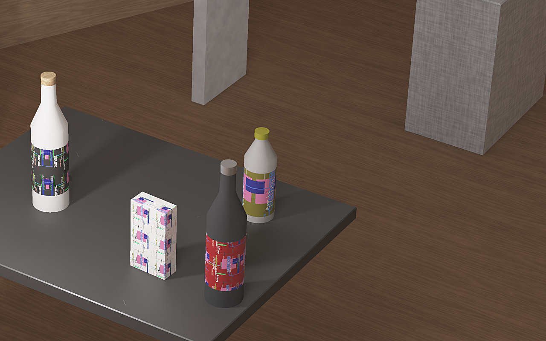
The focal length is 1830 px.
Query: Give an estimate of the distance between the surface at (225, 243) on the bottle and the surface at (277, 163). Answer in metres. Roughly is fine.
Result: 2
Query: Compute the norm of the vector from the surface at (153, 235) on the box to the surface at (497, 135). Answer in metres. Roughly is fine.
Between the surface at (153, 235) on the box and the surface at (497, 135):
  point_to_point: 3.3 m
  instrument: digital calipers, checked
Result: 3.3
